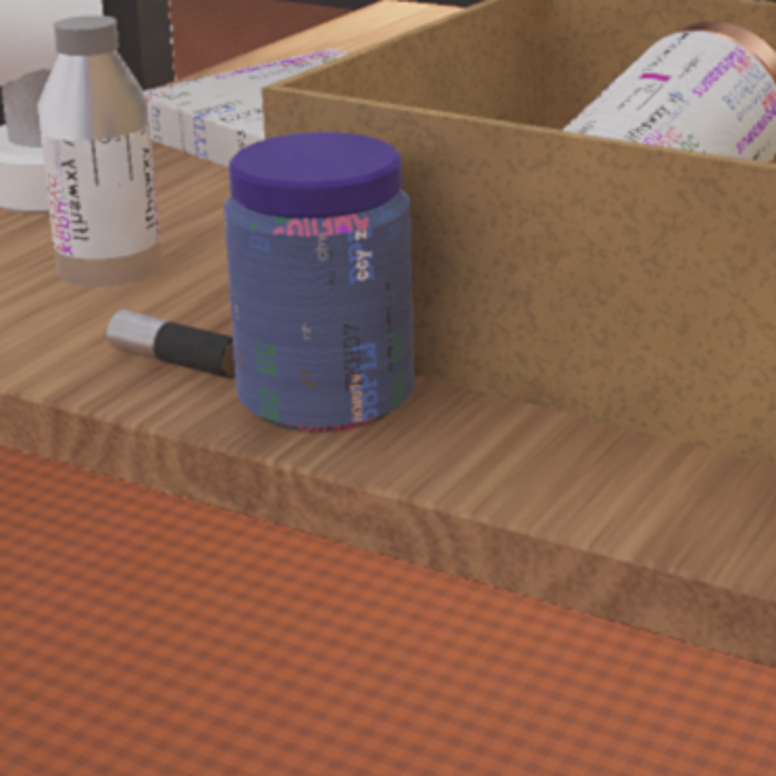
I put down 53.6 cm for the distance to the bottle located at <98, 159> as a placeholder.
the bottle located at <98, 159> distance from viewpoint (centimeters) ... 77.8
